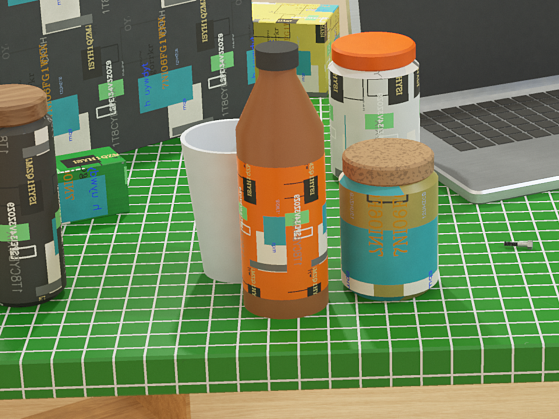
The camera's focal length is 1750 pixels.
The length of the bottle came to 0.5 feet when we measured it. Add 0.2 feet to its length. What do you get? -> 0.7 feet
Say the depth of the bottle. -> Roughly 3.1 feet
